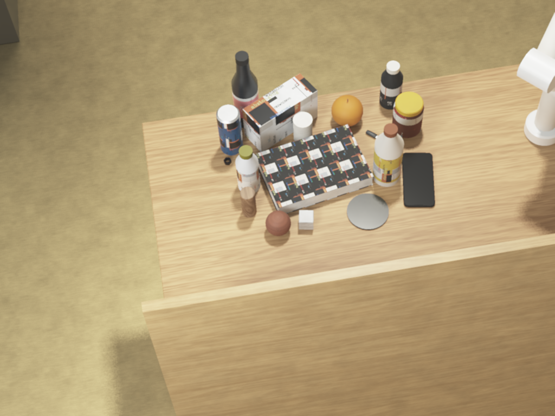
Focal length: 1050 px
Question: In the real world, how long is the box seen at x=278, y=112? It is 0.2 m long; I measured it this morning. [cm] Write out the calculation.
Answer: Actual span = 20.0 cm (as stated)
So the length is 20.0 cm.
